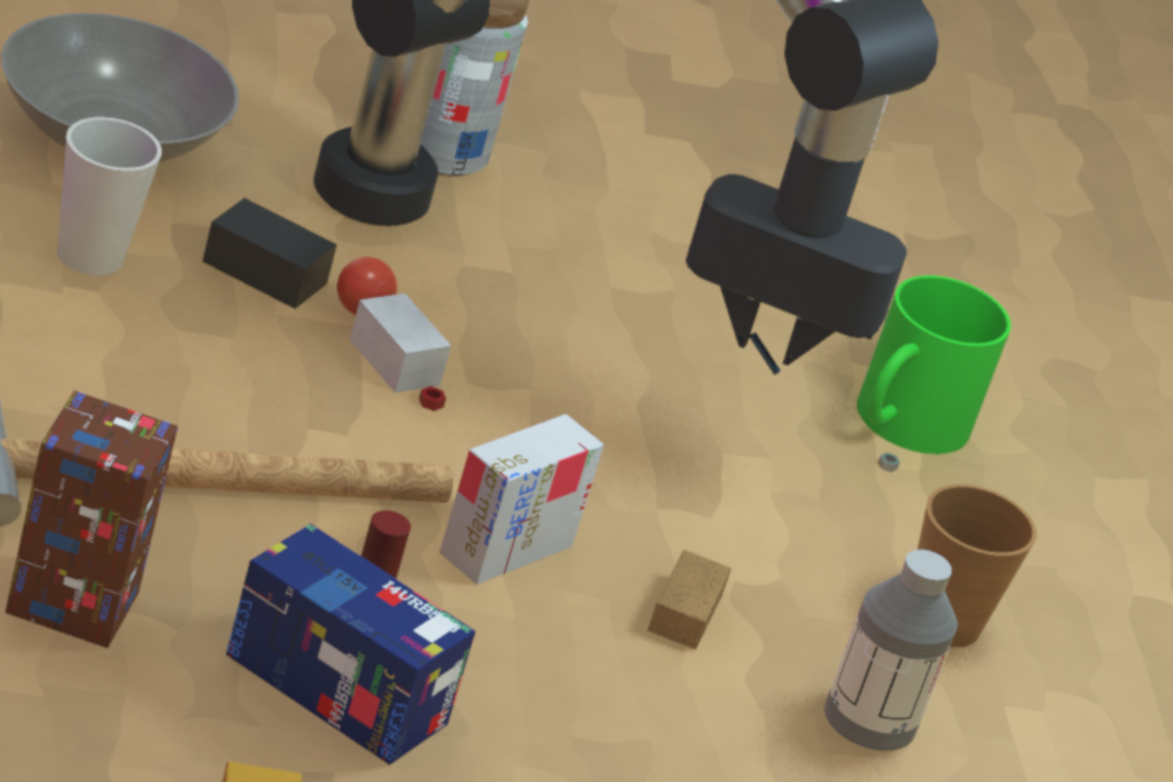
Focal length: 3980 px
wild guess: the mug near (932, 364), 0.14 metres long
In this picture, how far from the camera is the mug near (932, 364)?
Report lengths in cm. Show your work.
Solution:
Physical span ≈ 12.8 cm
Edges: (904, 447), (962, 283)
Apparent span = √((962 − 904)² + (447 − 283)²) = 174 px
Distance = focal length × physical span ÷ apparent span = 3980 × 12.8 ÷ 174 = 292.8 cm
